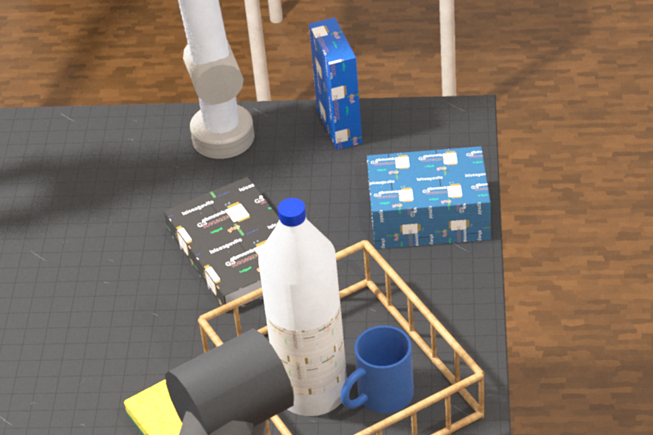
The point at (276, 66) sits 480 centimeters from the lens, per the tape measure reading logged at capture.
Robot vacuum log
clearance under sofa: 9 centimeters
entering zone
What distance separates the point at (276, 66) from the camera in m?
4.8 meters
